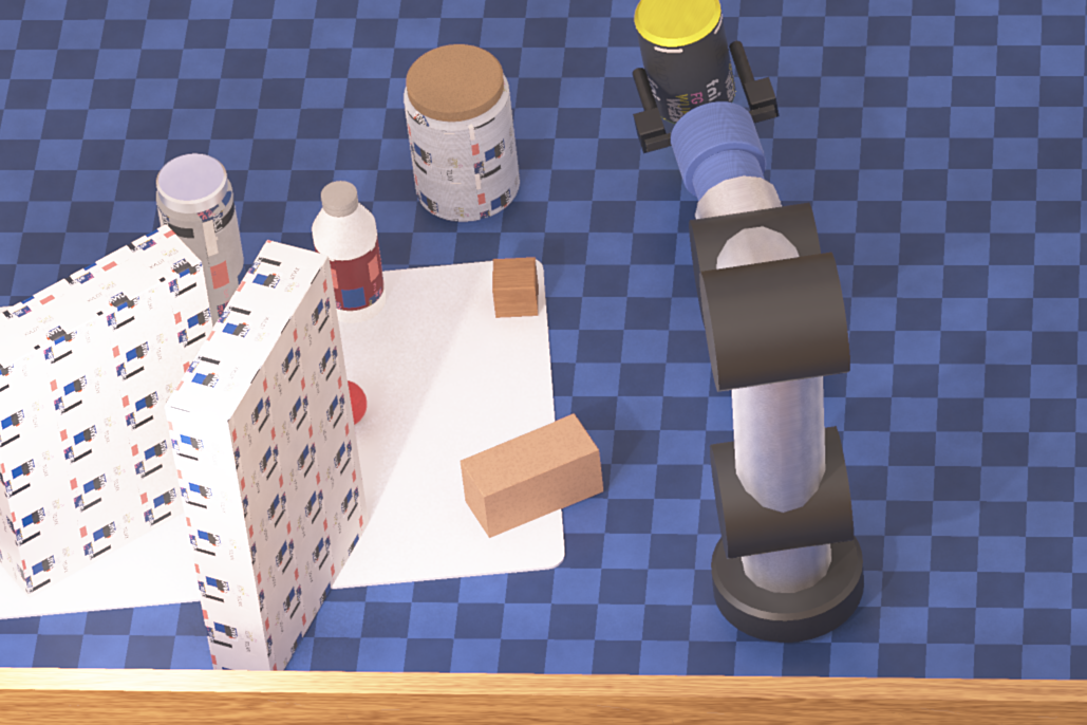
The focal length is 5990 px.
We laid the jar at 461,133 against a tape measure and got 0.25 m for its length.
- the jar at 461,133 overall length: 0.25 m
